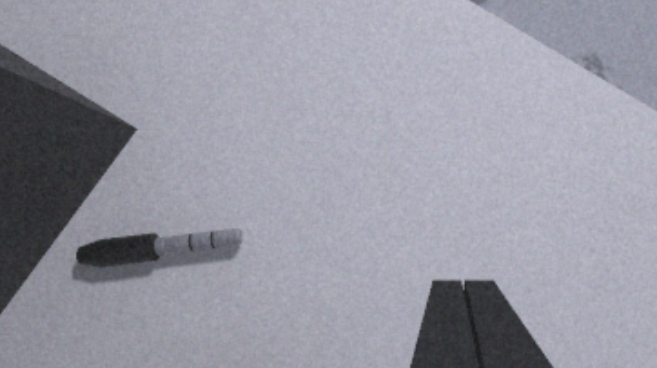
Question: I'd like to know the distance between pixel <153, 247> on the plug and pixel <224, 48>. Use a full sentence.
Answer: A string stretched from pixel <153, 247> on the plug to pixel <224, 48> would measure 79 millimetres.

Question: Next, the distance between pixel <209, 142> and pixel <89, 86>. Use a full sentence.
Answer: The straight-line distance between pixel <209, 142> and pixel <89, 86> is 50 millimetres.

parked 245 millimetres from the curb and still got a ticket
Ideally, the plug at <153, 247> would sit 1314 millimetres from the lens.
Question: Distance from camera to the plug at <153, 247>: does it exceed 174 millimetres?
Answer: yes

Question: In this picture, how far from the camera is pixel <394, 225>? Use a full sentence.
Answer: The camera sees pixel <394, 225> at a depth of 206 millimetres.

